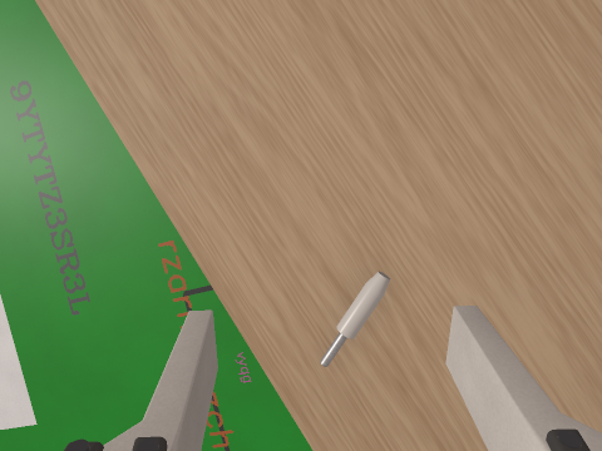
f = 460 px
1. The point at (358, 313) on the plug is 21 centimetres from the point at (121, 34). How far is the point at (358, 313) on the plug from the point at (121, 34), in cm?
21 centimetres
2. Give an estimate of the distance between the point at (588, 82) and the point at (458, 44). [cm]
6 centimetres
